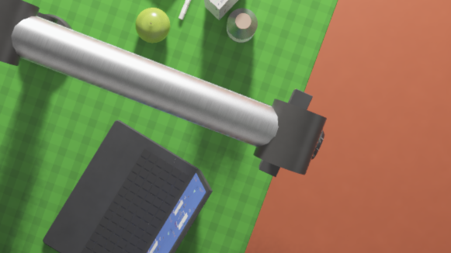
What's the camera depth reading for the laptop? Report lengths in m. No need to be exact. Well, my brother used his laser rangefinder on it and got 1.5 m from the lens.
1.5 m
